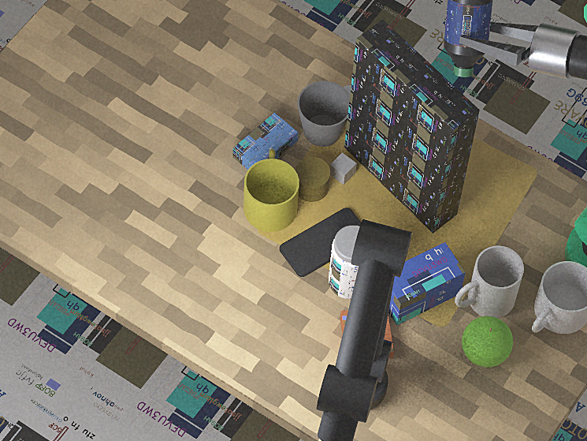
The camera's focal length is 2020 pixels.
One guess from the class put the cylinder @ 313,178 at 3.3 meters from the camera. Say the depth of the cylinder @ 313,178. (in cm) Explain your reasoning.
Physical size ≈ 4.9 cm
Edges: (299, 179), (328, 179)
Size in pixels = 328 − 299 = 29 px
Distance from the camera = focal length × physical size ÷ size in pixels = 2020 × 4.9 ÷ 29 = 341.3 cm
